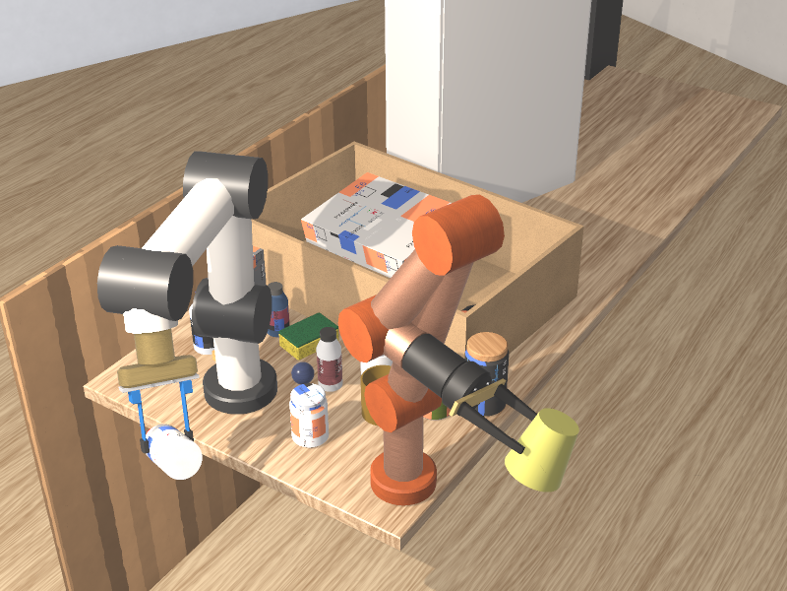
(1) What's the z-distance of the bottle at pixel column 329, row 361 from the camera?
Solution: Seen from the camera, the bottle at pixel column 329, row 361 lies at a depth of 2.11 m.
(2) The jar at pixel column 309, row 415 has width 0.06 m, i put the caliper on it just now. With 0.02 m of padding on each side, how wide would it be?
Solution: That comes to 0.1 m.
